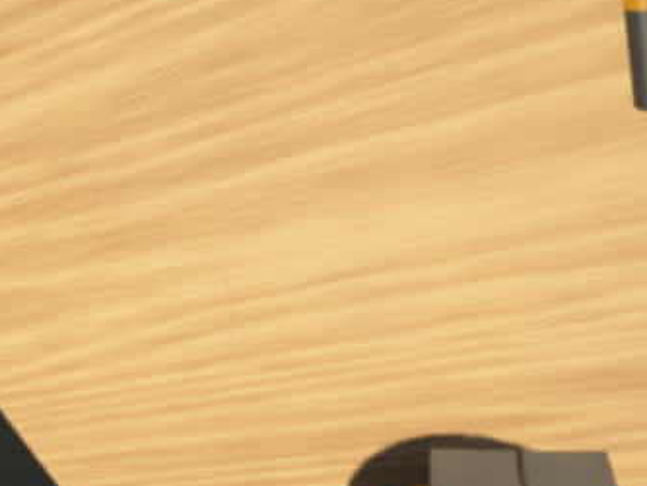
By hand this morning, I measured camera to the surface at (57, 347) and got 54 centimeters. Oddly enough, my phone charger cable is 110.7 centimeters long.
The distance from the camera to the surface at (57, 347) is 54 centimeters.
